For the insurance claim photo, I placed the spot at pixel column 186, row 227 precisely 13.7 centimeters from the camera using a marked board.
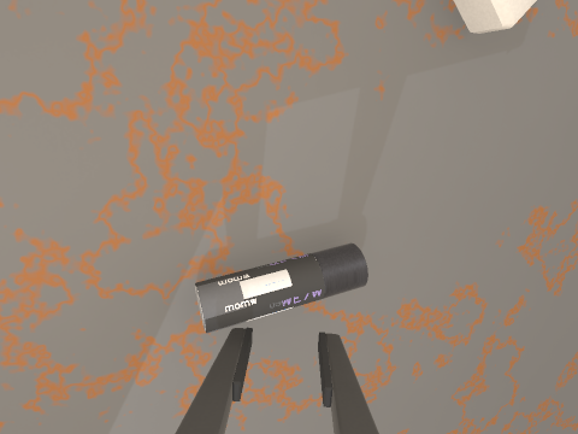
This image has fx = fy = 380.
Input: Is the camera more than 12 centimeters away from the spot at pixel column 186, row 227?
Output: Yep
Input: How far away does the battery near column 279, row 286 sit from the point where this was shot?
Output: 13.8 centimeters
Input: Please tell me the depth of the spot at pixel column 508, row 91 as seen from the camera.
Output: 17.2 centimeters
